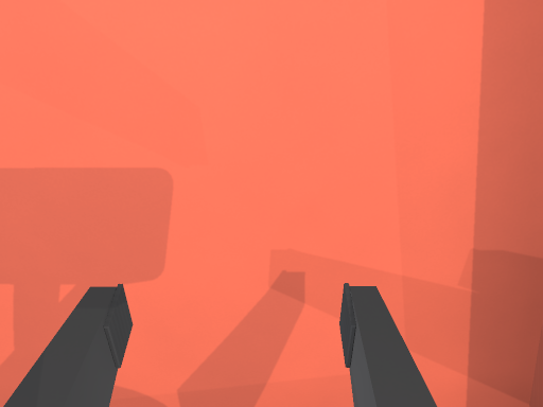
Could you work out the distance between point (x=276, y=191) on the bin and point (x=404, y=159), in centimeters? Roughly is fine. 4cm
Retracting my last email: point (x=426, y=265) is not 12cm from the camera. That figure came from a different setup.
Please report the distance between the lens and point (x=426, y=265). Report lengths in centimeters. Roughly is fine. 17cm
